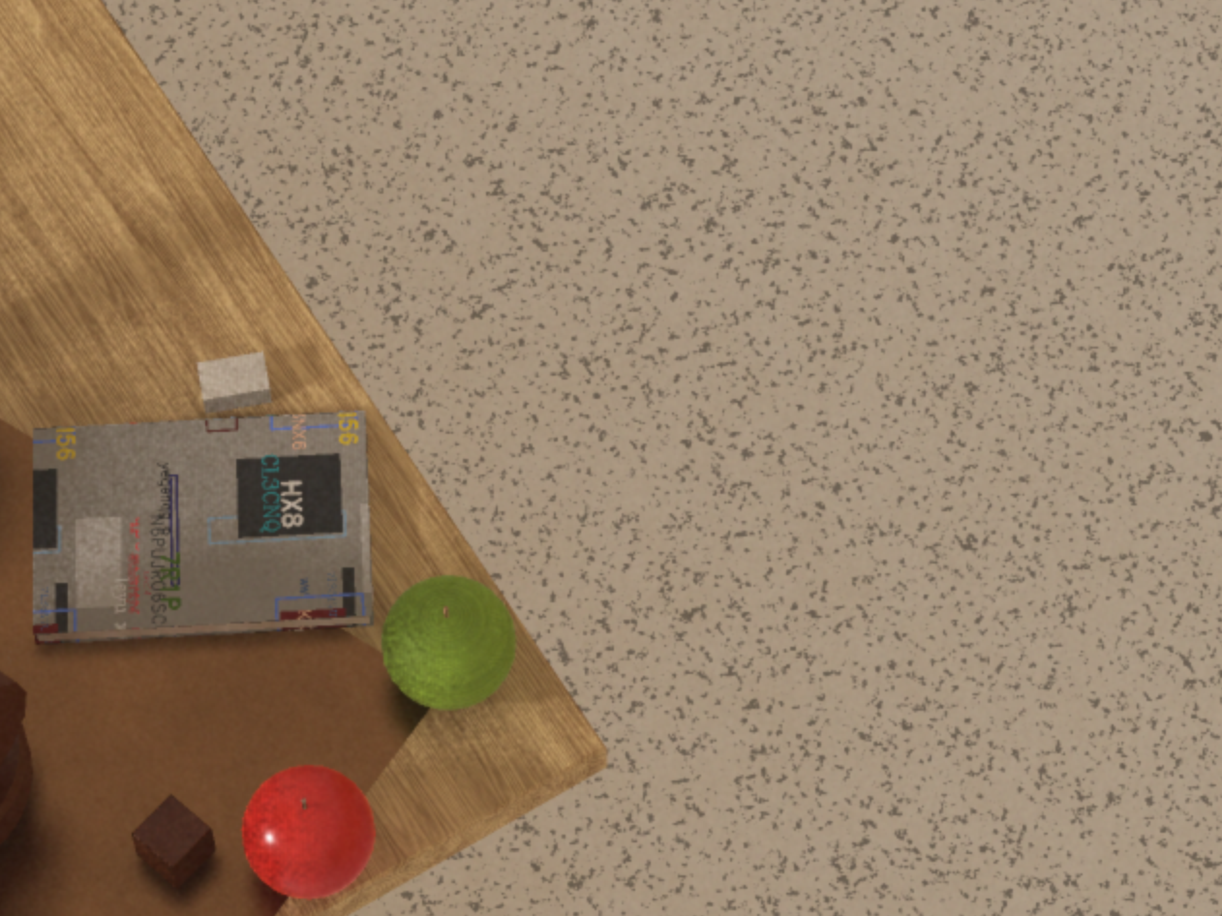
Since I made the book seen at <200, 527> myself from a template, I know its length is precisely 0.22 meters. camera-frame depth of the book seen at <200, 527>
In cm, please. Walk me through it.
Physical span = 22.0 cm (your figure)
Edges: (34, 536), (368, 518)
Span in pixels = √((368 − 34)² + (536 − 518)²) = 334 px
Focal length ≈ 4850 px
Depth = focal length × physical span / span in pixels = 4850 × 22.0 / 334 = 319.5 cm
